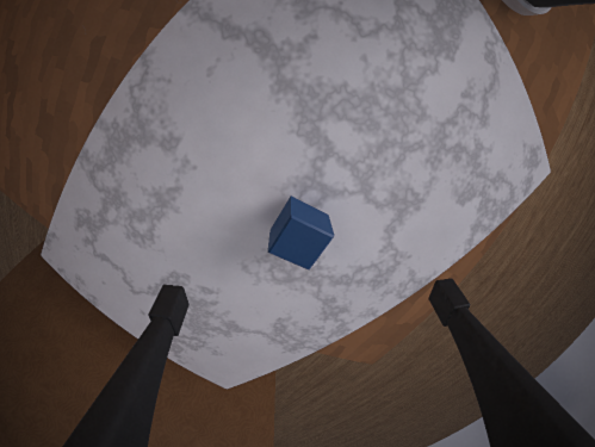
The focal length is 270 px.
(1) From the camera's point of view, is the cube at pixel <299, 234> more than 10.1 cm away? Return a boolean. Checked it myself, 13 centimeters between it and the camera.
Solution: True
